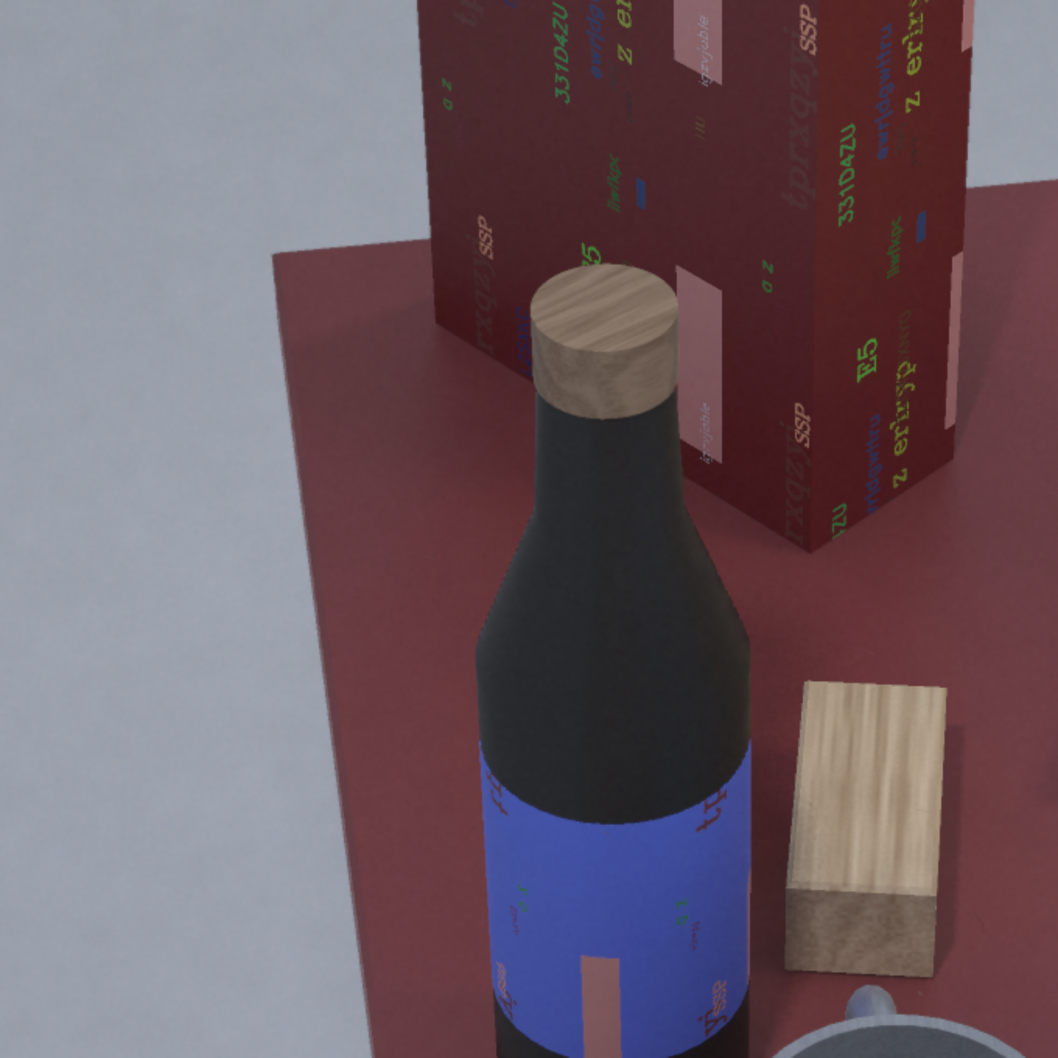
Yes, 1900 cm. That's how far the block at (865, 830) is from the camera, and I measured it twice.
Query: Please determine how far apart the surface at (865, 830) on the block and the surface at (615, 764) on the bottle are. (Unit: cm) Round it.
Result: 15 cm
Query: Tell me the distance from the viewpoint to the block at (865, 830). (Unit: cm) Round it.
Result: 1900 cm can't be right. It looks like about 99 cm.
